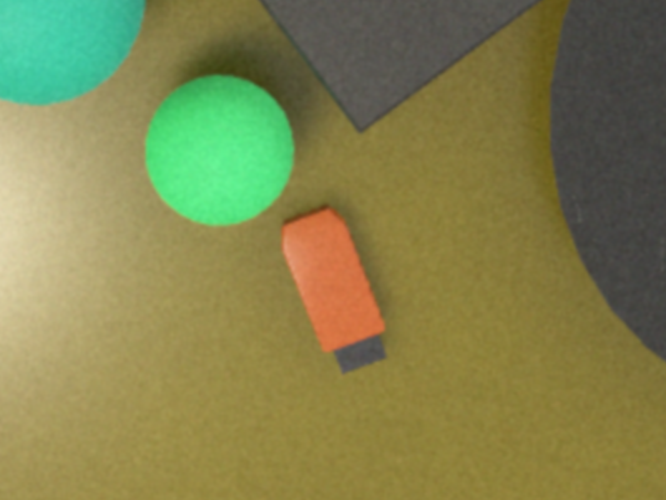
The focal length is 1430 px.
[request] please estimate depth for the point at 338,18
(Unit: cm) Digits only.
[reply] 37
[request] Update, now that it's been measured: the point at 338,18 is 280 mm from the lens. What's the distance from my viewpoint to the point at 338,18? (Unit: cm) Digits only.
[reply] 28
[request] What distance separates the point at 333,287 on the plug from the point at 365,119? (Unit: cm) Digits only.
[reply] 4.3
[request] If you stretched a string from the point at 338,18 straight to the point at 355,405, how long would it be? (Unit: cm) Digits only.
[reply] 9.3
